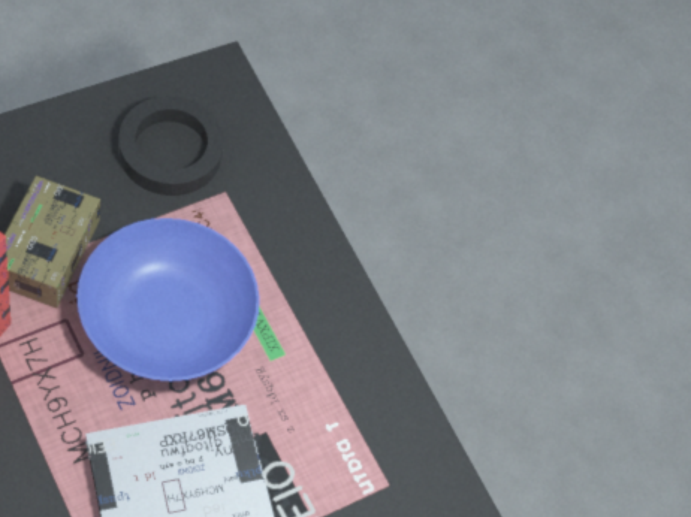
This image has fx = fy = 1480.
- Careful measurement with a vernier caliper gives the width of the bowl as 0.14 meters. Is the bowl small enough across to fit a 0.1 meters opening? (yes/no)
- No
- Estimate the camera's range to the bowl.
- That's 1.18 meters.
